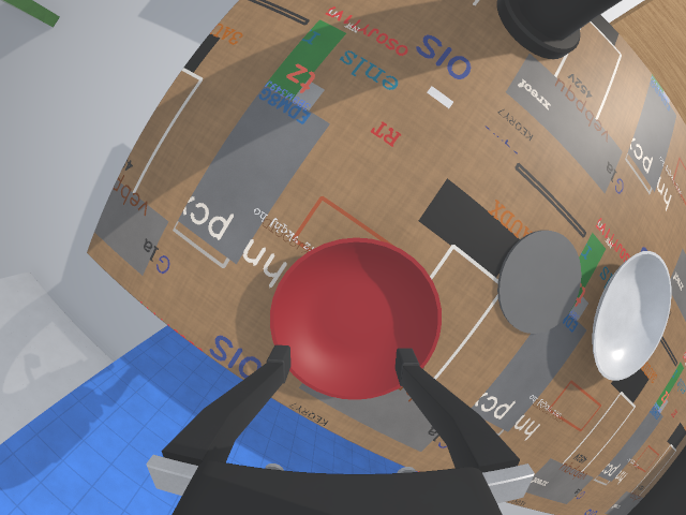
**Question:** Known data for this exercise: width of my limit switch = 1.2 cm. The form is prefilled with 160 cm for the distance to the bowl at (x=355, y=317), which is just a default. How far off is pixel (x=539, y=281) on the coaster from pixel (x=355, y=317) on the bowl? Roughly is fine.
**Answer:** 17 cm

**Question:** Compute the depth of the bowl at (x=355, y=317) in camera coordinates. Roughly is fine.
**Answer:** 25 cm

